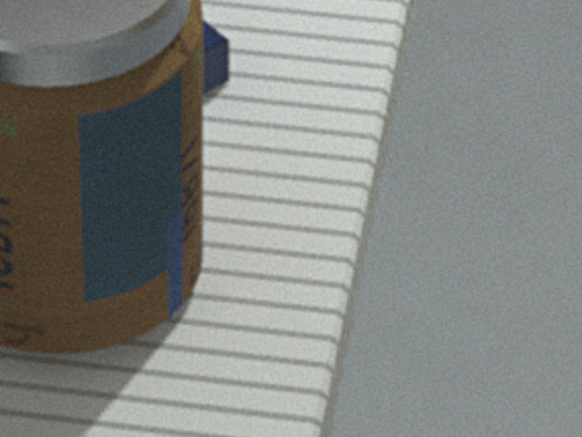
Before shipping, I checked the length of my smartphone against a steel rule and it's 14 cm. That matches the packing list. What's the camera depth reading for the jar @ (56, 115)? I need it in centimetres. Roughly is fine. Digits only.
102

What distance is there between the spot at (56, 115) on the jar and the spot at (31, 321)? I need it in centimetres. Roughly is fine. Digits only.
8

